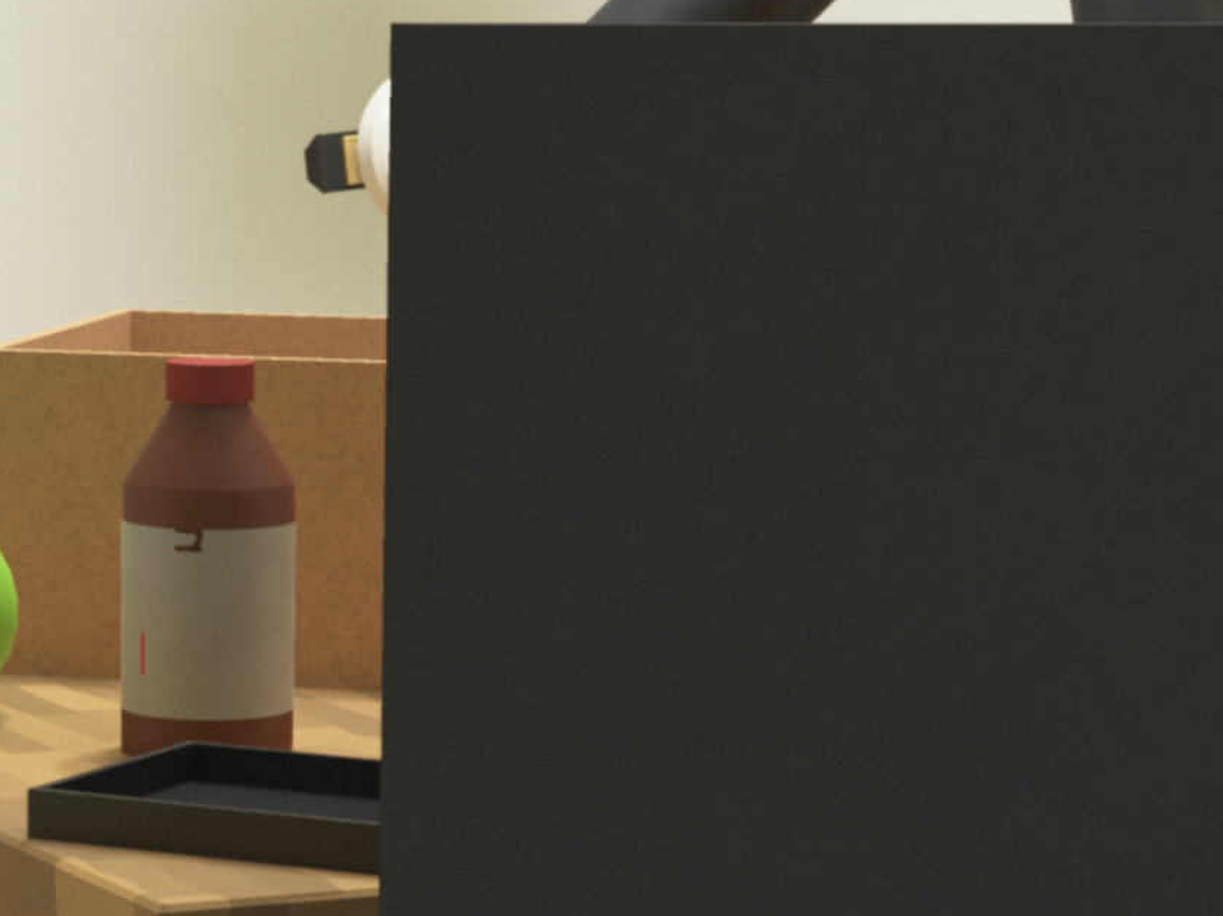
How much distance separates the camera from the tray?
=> 1.59 metres
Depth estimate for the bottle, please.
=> 1.67 metres
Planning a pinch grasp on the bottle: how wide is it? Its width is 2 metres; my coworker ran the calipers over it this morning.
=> About 0.06 metres, going by the photo. Is 2 metres a typo?
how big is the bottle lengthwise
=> 0.13 metres
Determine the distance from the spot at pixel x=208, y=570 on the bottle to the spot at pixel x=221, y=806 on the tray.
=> 0.11 metres
